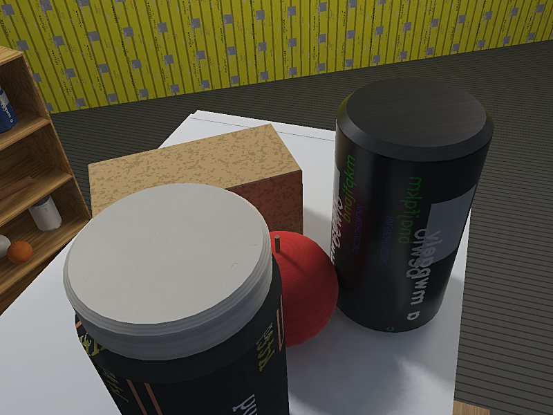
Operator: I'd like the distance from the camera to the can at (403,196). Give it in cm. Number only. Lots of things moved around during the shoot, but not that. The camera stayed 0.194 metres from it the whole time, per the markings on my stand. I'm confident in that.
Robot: 19.4
